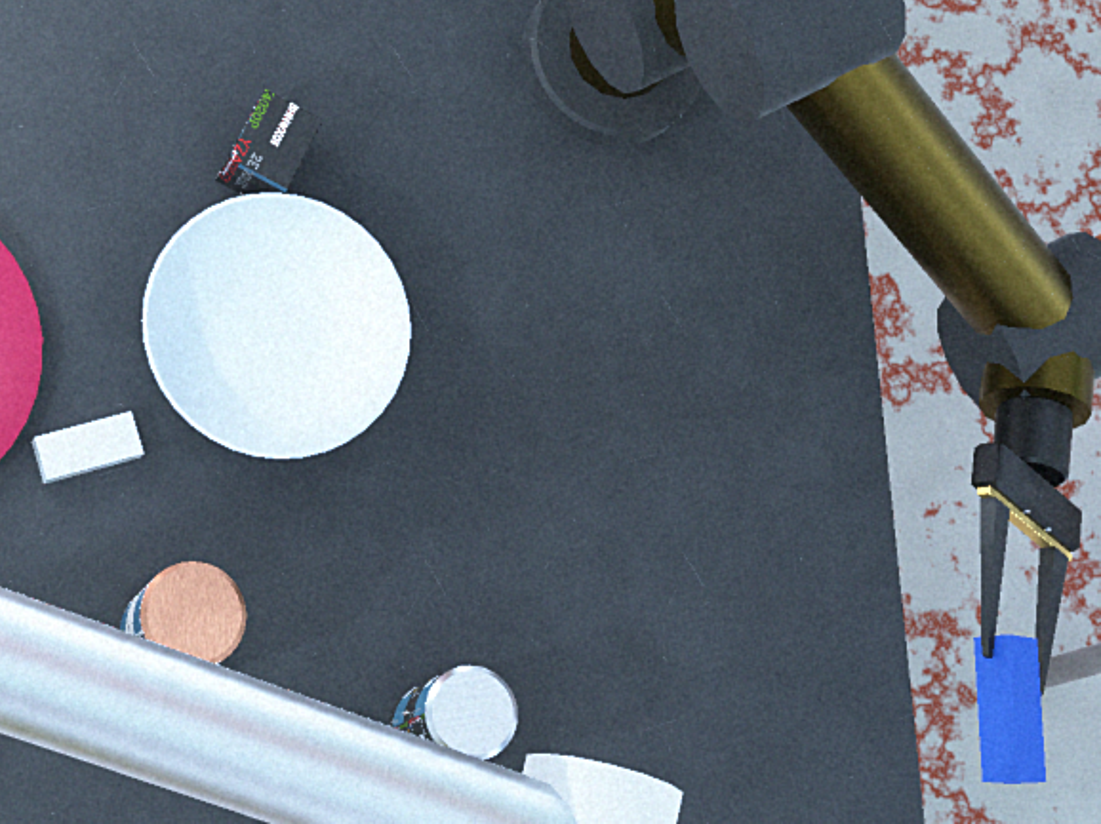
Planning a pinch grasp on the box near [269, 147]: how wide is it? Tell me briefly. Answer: 0.05 meters, roughly.
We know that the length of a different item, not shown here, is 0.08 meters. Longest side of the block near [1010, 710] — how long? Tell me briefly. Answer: Roughly 0.1 meters.
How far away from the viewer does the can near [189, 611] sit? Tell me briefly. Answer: About 2.18 meters from the camera.
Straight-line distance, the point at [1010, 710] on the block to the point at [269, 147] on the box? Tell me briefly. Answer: Approximately 0.67 meters.
